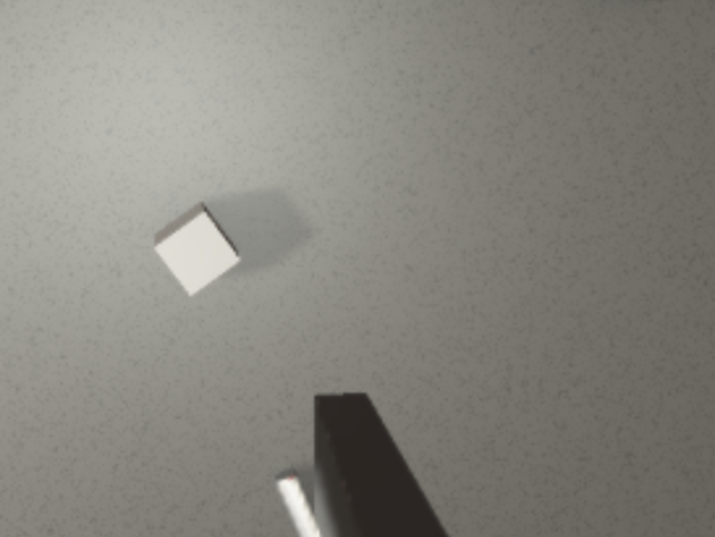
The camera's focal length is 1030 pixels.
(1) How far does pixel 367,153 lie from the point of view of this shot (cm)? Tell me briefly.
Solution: In camera coordinates, pixel 367,153 has a depth of 44.6 cm.
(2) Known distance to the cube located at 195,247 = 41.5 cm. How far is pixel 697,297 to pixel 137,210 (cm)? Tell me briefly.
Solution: Between pixel 697,297 and pixel 137,210, the distance is 25.6 cm.
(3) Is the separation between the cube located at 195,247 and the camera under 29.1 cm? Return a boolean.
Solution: False
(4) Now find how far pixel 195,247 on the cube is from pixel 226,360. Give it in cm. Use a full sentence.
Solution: In the real scene, pixel 195,247 on the cube and pixel 226,360 are separated by 6.5 cm, point to point.
